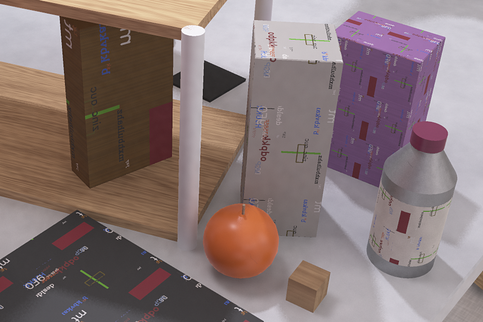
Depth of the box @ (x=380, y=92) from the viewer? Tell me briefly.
Depth: 77.4cm.
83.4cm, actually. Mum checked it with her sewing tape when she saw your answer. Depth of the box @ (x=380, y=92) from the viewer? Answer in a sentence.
That's given as 83.4cm.
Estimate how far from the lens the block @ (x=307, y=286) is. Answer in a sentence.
That's 71.9cm.
